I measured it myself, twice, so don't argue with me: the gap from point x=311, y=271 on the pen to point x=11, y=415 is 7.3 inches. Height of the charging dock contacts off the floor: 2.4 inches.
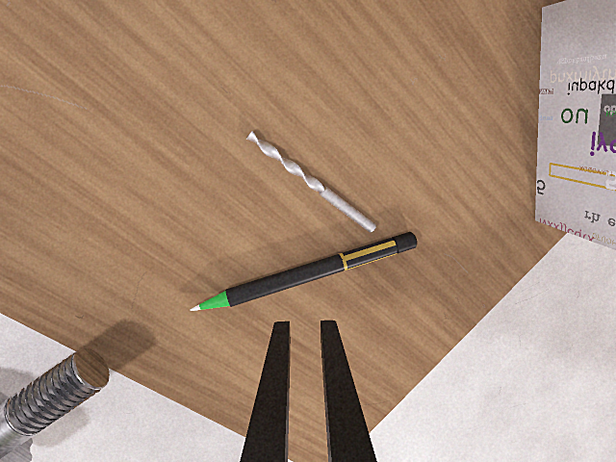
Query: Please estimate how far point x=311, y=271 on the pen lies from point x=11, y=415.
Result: The 3D distance between point x=311, y=271 on the pen and point x=11, y=415 comes to 7.3 inches.
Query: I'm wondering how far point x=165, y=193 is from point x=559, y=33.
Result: Point x=559, y=33 and point x=165, y=193 are 10.3 inches apart.
